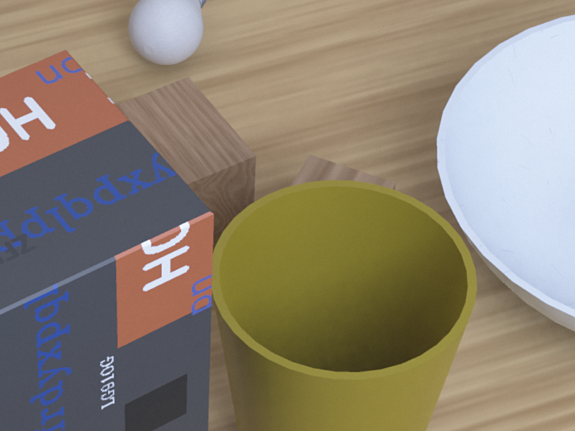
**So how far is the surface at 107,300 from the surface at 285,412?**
roughly 5.5 inches

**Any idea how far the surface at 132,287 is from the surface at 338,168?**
roughly 9.9 inches

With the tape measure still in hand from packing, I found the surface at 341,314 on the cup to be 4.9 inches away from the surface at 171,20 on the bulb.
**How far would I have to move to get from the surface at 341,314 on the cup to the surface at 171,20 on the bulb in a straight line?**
4.9 inches

